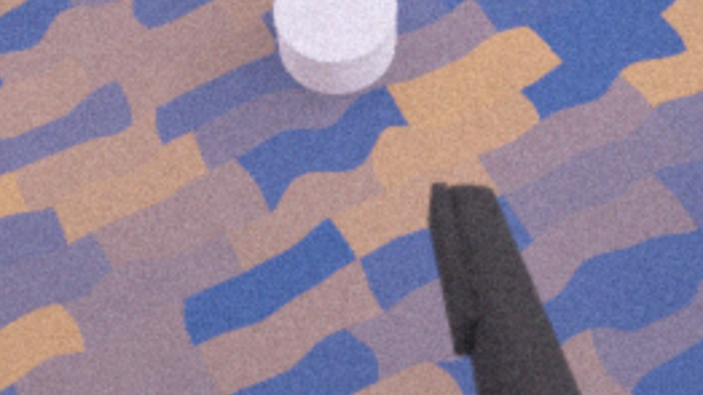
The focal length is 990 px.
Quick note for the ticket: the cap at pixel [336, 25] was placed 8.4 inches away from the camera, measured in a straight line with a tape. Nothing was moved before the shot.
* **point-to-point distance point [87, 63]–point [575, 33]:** 4.5 inches
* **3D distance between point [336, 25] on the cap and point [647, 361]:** 3.6 inches
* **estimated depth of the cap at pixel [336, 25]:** 8.4 inches
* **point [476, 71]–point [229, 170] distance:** 2.4 inches
